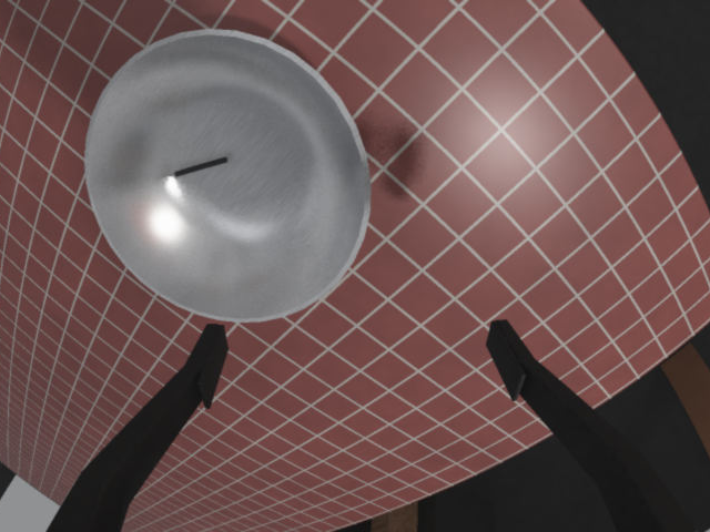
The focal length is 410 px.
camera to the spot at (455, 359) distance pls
320 mm

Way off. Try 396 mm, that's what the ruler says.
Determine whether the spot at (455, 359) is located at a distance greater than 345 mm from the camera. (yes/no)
yes

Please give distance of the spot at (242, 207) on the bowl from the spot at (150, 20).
178 mm

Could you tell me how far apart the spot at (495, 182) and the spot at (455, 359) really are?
186 mm

